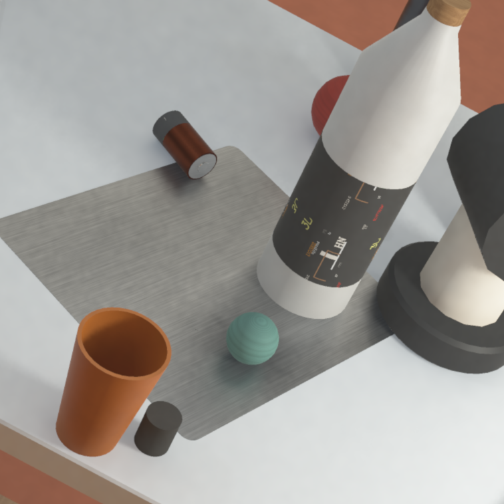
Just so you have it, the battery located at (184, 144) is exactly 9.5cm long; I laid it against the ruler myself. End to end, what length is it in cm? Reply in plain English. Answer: 9.5cm, going by the figure you gave.
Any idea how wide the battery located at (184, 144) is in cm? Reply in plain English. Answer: 4.4cm wide.
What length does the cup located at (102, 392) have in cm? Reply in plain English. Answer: 15cm end to end.
